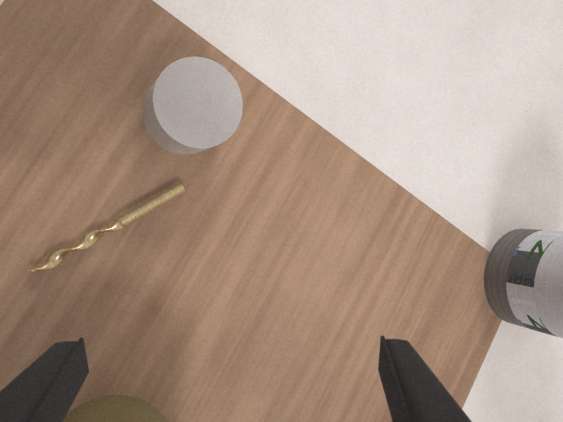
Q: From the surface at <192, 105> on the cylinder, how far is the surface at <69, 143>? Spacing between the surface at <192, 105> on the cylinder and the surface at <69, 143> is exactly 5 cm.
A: 5 cm
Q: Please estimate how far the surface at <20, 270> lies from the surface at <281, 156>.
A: 11.1 cm
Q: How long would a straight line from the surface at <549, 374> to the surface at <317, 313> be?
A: 15.7 cm
